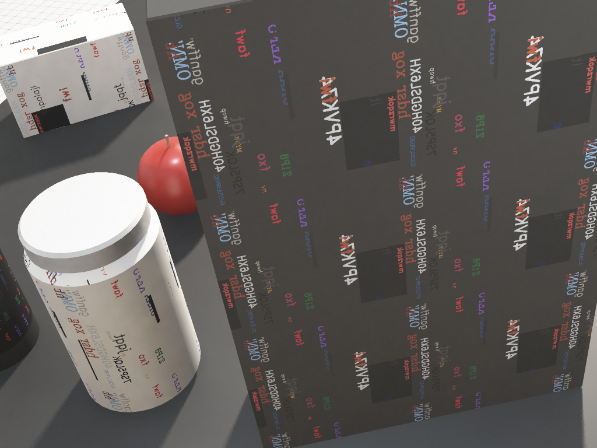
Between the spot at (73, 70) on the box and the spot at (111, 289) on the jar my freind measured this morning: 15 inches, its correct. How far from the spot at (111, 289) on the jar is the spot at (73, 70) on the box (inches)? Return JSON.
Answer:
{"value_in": 15}
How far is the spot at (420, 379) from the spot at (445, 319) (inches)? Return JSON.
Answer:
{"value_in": 2}
